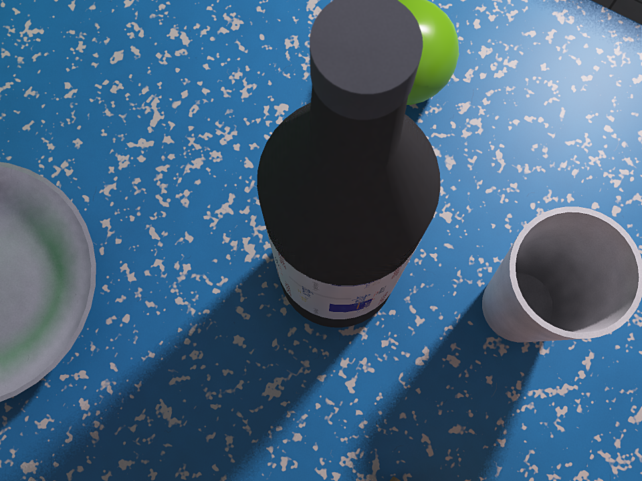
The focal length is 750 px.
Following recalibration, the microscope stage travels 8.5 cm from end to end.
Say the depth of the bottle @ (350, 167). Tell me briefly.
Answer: The distance from the camera to the bottle @ (350, 167) is 24.8 cm.
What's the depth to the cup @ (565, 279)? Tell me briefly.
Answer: The cup @ (565, 279) is at a depth of 45.6 cm.
